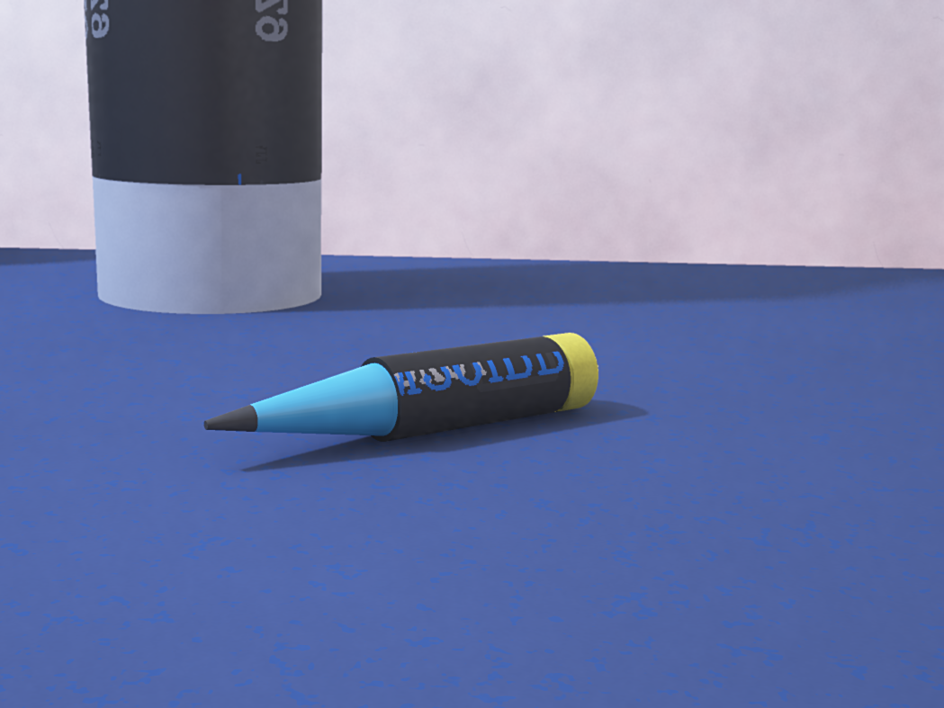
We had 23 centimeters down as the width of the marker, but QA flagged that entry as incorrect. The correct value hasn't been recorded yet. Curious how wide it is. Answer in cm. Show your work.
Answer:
Distance ≈ 22.7 cm
Opposite edges: (395, 354), (406, 437)
Apparent span = √((406 - 395)² + (437 - 354)²) = 84 px
Focal length ≈ 1140 px
Real span = distance · apparent span / focal length = 22.7 · 84 / 1140 = 1.7 cm
